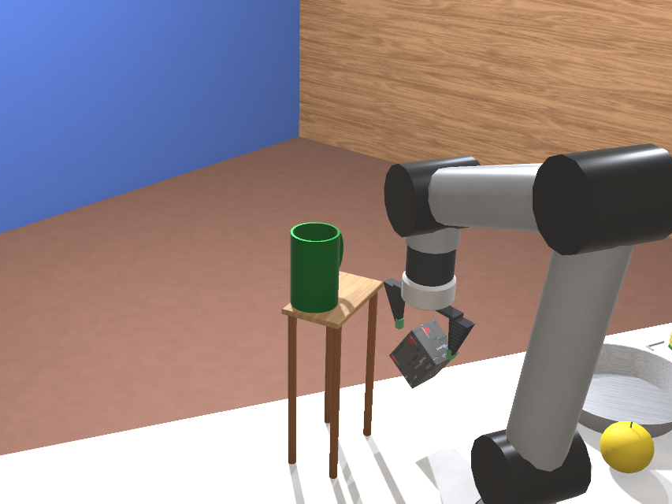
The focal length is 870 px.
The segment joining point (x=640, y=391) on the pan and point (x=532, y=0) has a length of 318.3 centimeters.
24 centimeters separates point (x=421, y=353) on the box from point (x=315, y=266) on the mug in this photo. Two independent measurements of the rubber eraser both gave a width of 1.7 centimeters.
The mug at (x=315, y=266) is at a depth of 104.7 centimeters.
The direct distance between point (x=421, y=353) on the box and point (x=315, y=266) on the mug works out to 24 centimeters.
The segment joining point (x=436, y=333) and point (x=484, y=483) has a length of 25.6 centimeters.
